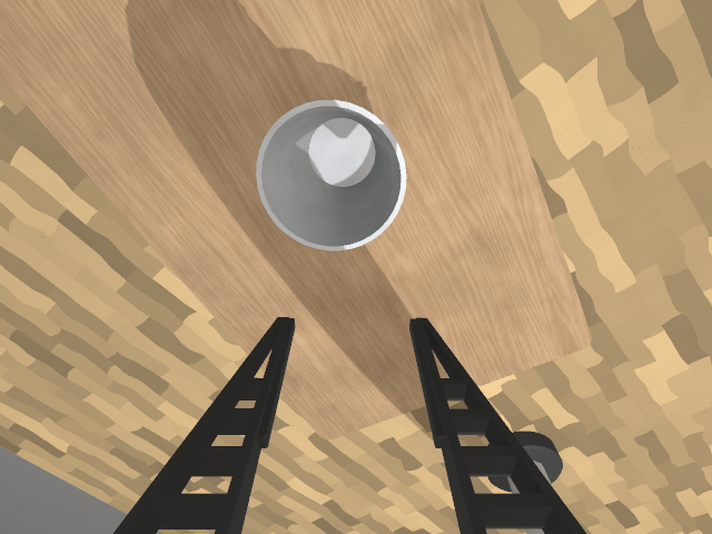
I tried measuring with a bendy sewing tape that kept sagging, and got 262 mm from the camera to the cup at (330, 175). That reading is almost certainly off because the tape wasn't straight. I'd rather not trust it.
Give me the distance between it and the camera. 293 mm
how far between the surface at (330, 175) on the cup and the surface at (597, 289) 275 mm
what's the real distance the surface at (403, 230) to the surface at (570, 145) 147 mm
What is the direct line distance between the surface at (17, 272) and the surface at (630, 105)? 563 mm
